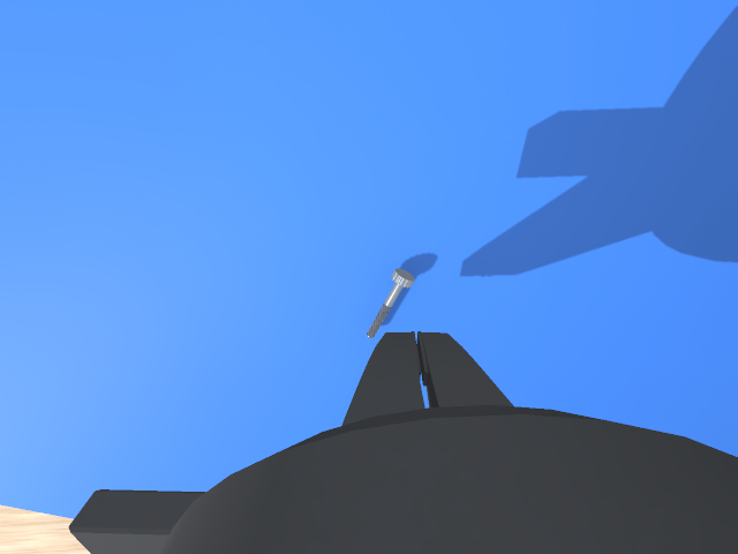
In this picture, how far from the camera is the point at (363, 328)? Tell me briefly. Estimated at 114 millimeters.
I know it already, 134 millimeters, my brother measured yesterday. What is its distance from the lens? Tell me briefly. From what you told me, 134 millimeters.
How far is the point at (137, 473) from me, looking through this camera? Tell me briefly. Depth: 178 millimeters.
